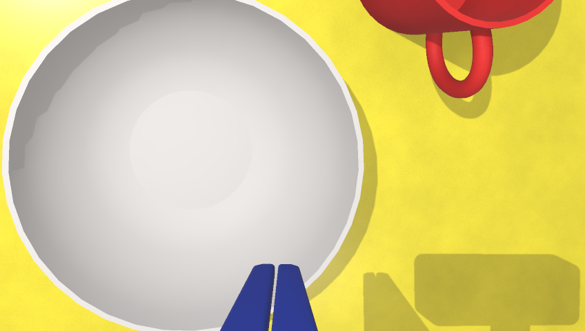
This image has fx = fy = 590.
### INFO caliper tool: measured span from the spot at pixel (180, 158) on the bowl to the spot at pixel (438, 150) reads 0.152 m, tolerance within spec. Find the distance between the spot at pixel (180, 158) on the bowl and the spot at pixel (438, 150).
0.152 m

